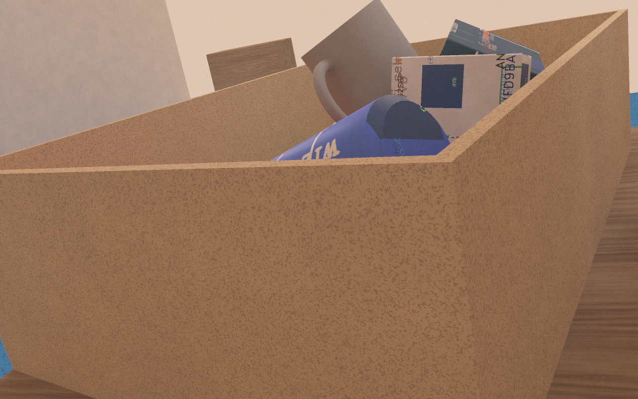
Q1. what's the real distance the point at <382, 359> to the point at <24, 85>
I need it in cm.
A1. Straight-line distance, the point at <382, 359> to the point at <24, 85>: 421.7 cm.

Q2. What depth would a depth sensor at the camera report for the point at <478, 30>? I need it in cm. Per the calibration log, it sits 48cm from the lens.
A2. Seen from the camera, the point at <478, 30> lies at a depth of 48 cm.

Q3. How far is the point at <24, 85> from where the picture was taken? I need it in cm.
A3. Seen from the camera, the point at <24, 85> lies at a depth of 378.9 cm.

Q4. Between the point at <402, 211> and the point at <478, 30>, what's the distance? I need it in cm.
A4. Taking depth into account, the point at <402, 211> and the point at <478, 30> are 33.2 cm apart.

